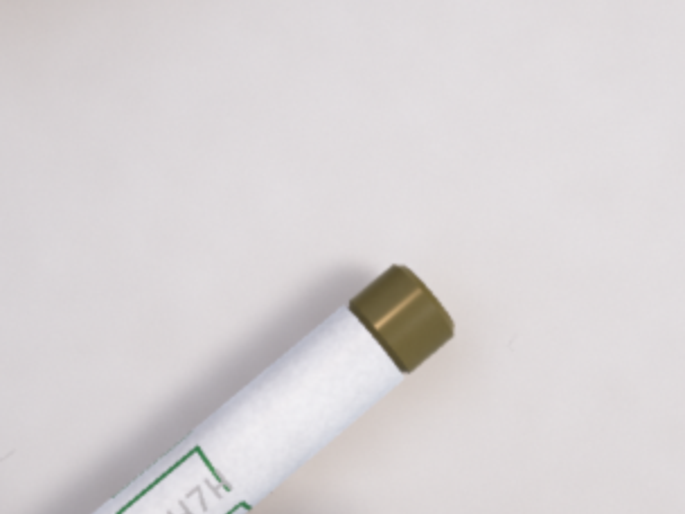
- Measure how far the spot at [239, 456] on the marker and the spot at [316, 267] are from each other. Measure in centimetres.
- Close to 3.2 cm.
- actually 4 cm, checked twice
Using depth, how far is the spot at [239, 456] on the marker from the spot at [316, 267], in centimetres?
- It's 4 cm.
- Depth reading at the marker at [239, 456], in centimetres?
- It's 16.2 cm away.
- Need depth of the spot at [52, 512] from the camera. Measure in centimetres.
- The camera is 18.1 cm from the spot at [52, 512].
